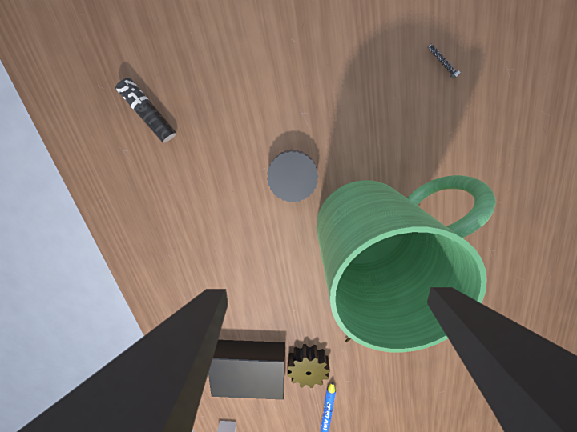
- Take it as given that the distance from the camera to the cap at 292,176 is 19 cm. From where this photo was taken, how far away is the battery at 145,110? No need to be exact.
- approx. 18 cm
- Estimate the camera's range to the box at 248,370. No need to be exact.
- approx. 25 cm
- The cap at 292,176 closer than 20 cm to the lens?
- yes
